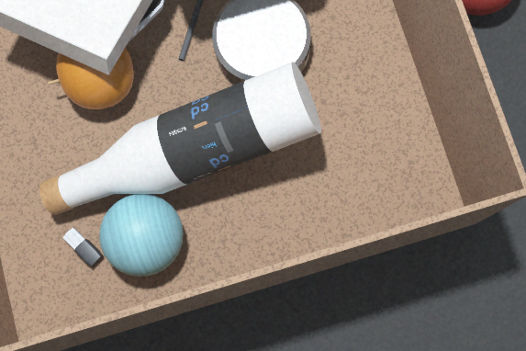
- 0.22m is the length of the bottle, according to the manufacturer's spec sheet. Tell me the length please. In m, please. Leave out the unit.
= 0.22
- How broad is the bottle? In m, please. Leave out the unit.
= 0.05
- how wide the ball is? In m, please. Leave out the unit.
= 0.06
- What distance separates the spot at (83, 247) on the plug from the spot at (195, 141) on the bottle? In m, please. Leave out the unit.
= 0.14
